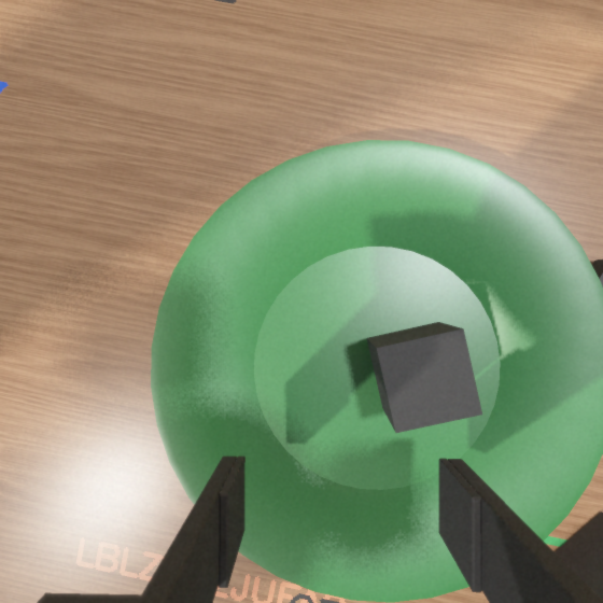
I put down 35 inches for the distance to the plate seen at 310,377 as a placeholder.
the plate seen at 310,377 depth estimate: 6.5 inches.
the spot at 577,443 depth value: 6 inches.
